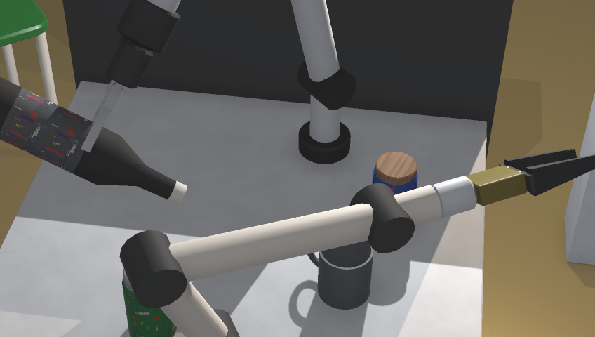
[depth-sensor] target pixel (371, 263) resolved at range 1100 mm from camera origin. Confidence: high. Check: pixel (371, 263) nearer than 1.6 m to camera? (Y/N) Y.
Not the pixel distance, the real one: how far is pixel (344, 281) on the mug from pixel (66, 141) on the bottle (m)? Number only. 0.31
